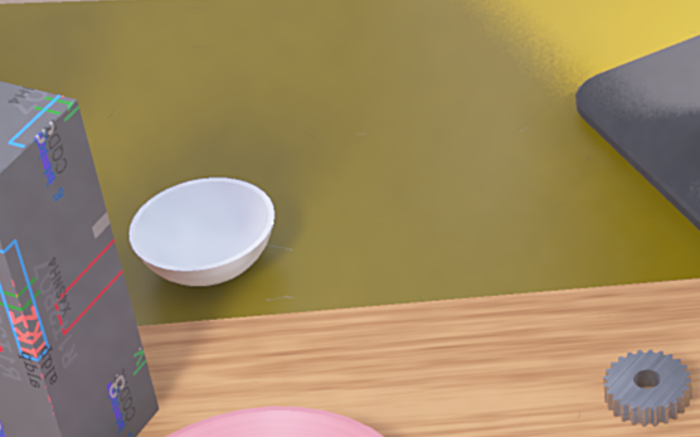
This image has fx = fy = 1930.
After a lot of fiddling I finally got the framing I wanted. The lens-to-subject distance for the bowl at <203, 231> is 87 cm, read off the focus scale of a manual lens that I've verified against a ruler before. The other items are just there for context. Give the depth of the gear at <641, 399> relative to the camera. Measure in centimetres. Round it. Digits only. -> 74
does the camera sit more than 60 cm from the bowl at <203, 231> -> Yes
